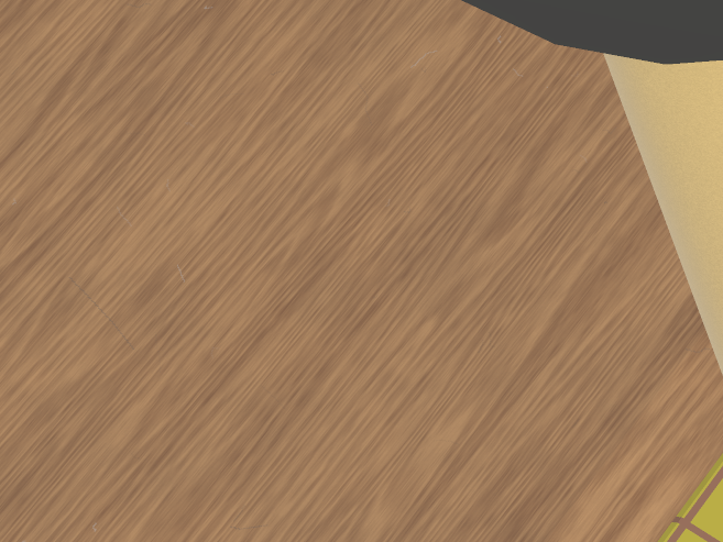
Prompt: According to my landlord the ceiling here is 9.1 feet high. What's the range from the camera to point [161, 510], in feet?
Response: 6.4

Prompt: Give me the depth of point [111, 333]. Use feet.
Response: 6.6

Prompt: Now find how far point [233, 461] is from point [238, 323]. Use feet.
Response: 0.3

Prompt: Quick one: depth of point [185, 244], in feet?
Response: 6.6

